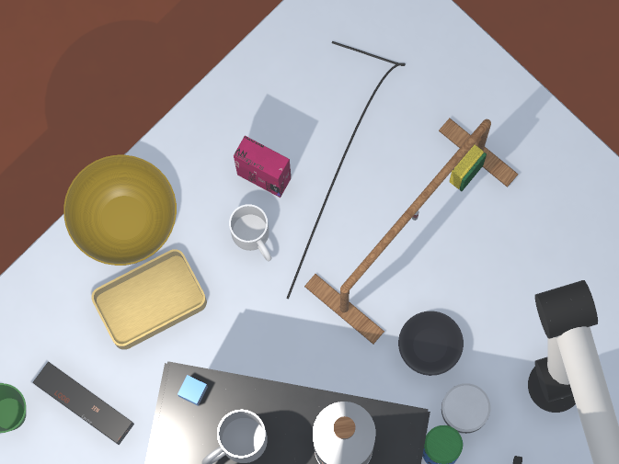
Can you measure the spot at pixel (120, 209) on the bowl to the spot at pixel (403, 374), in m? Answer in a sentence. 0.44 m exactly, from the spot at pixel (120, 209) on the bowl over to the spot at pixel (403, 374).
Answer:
I'll go with the given 0.44 m.
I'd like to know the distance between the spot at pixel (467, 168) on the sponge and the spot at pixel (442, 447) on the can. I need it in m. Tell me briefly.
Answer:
0.36 m
